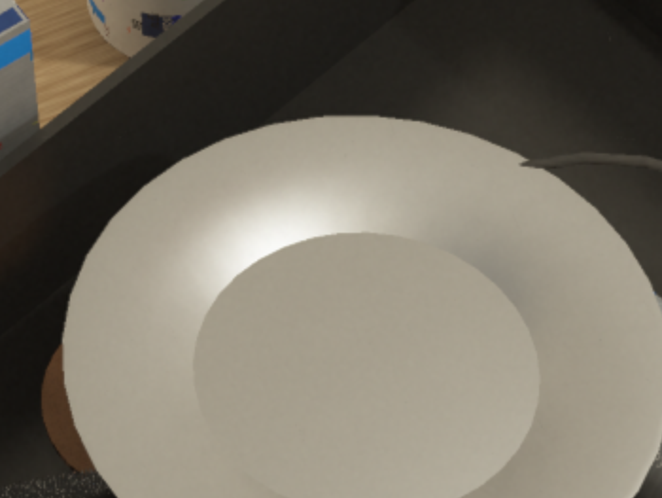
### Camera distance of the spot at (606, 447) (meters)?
Roughly 1.3 metres.

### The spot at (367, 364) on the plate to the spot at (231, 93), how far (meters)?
Roughly 0.16 metres.

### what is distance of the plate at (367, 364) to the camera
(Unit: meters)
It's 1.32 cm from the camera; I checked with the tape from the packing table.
It looks closer to 1.32 metres, so I'd double-check that 1.32 cm.

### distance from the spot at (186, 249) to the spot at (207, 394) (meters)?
Roughly 0.06 metres.

